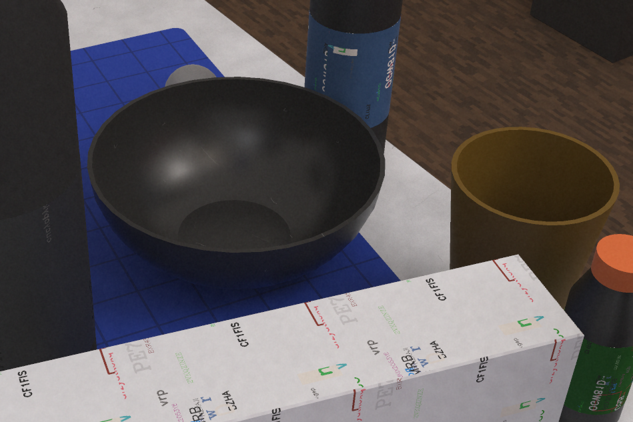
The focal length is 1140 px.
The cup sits 27 inches from the camera.
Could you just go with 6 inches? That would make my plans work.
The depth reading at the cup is 27 inches.
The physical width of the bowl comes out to 7 inches.
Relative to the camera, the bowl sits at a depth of 31 inches.
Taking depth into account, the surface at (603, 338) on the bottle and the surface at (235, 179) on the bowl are 11 inches apart.
